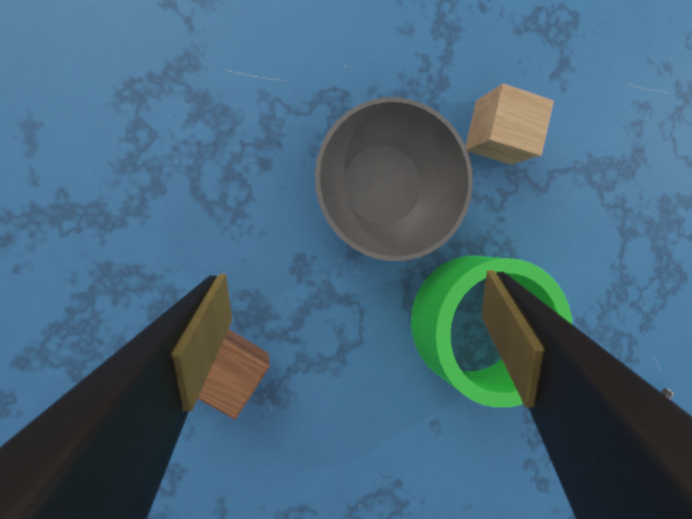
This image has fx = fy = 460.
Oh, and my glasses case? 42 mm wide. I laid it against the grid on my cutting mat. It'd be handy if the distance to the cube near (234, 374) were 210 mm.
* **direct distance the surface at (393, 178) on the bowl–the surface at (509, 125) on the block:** 83 mm
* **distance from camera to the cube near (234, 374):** 276 mm
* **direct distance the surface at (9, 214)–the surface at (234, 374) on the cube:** 168 mm
